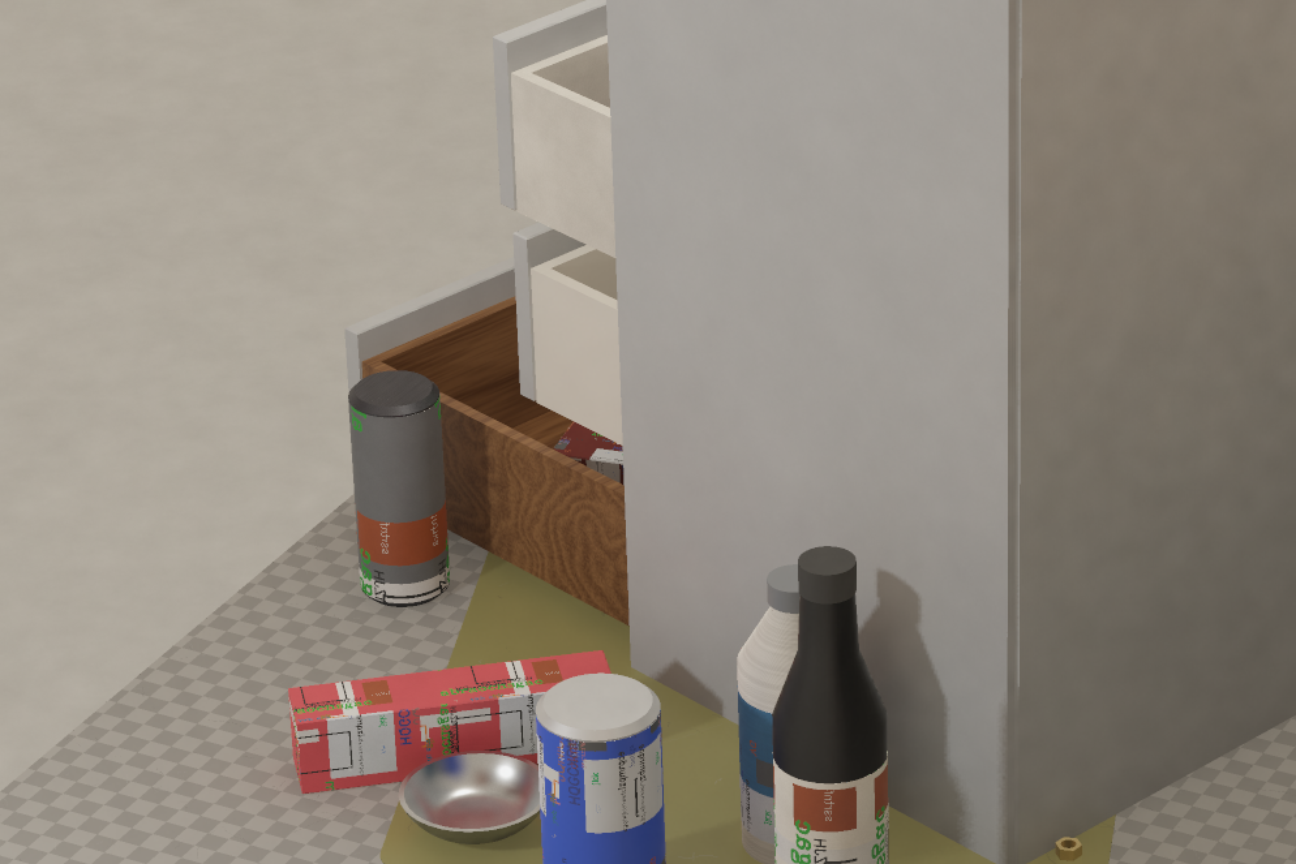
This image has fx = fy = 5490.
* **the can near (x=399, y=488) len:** 0.14 meters
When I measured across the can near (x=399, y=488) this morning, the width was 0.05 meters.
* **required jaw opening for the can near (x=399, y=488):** 0.05 meters
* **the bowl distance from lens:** 2.91 meters
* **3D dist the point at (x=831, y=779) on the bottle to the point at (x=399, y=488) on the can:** 0.44 meters
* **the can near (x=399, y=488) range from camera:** 3.05 meters
